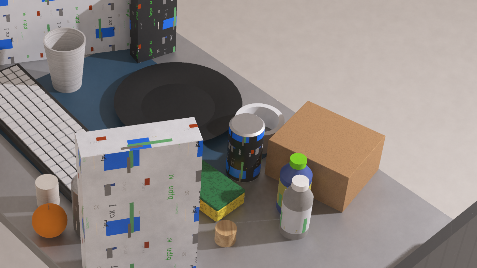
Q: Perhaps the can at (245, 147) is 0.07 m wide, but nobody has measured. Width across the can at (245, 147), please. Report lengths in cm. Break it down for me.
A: Distance from the camera ≈ 183.6 cm
Opposite edges: (227, 145), (262, 149)
Size in the image = √((262 − 227)² + (149 − 145)²) = 35 px
Focal length ≈ 1000 px
Actual size = distance from the camera × size in the image ÷ focal length = 183.6 × 35 ÷ 1000 = 6.4 cm
